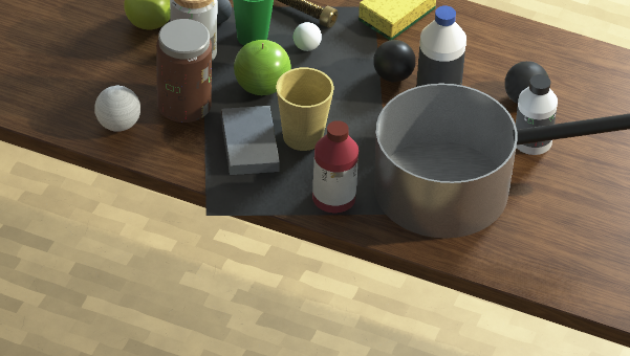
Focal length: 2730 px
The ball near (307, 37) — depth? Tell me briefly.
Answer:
Roughly 4.1 metres from the viewpoint.
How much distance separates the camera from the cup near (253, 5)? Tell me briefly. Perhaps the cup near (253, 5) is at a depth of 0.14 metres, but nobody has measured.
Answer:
About 4.06 metres from the camera.
